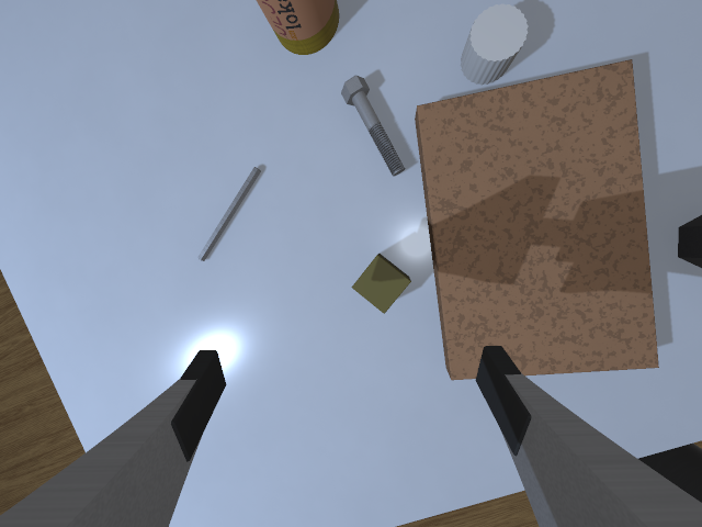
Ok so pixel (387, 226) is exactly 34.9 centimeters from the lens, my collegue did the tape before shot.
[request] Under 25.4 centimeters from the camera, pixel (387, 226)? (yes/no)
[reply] no
